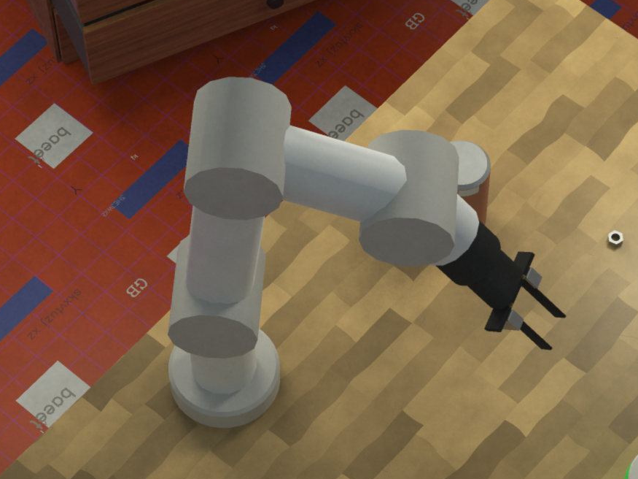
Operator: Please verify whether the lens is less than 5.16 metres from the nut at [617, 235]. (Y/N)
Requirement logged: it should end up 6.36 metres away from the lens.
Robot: Y.
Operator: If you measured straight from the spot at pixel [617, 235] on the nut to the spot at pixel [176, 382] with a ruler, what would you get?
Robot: 0.54 metres.
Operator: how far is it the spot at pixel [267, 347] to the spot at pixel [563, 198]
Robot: 0.41 metres.
